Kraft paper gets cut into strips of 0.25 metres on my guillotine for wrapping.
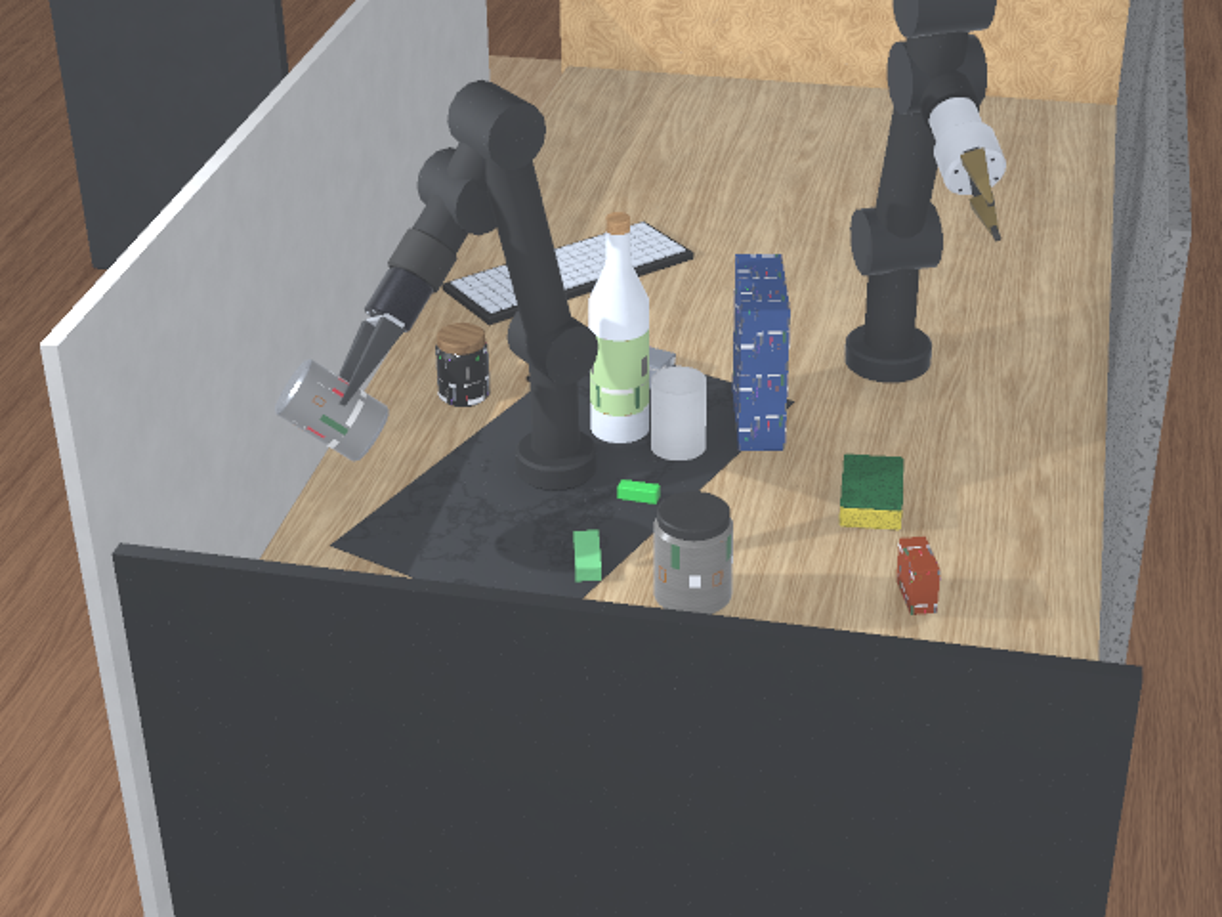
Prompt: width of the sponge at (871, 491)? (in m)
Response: 0.07 metres

